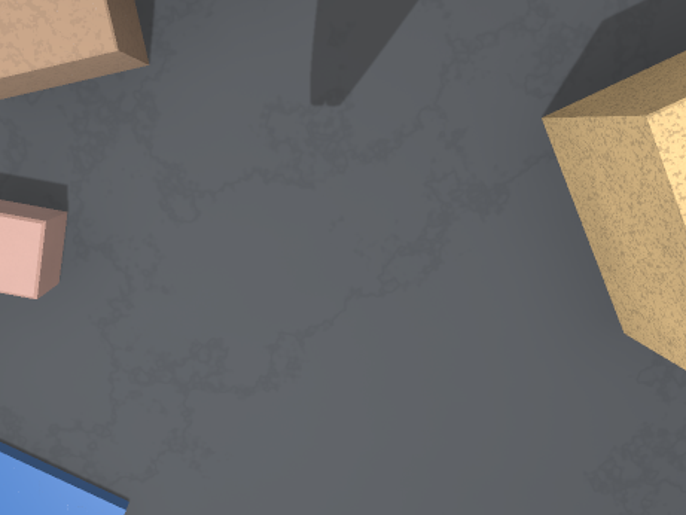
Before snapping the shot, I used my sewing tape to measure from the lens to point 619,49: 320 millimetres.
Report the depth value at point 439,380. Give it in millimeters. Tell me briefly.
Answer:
The camera is 340 millimetres from point 439,380.
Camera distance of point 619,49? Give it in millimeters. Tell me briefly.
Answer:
The camera is 320 millimetres from point 619,49.
